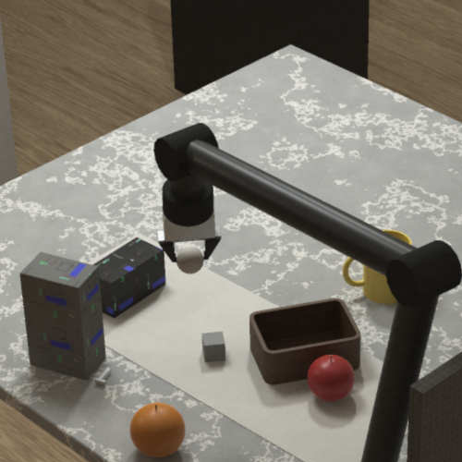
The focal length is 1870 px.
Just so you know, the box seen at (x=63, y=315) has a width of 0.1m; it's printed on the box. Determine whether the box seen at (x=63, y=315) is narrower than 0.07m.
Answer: No
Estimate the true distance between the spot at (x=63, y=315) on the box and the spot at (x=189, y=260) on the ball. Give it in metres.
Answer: 0.23m
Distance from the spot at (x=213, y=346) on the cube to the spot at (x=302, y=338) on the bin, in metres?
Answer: 0.13m
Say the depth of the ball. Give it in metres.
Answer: 2.27m
